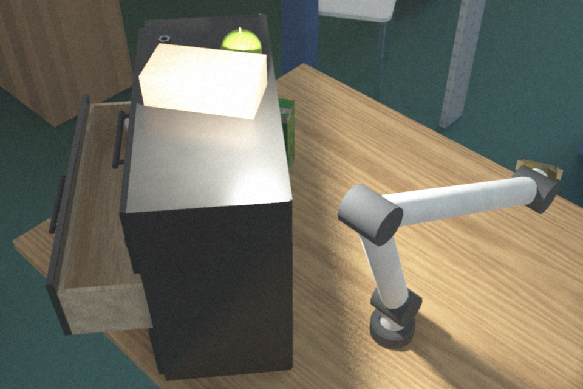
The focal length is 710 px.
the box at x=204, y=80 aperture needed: 10.9 cm
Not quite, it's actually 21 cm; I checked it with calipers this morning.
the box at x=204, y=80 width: 21 cm
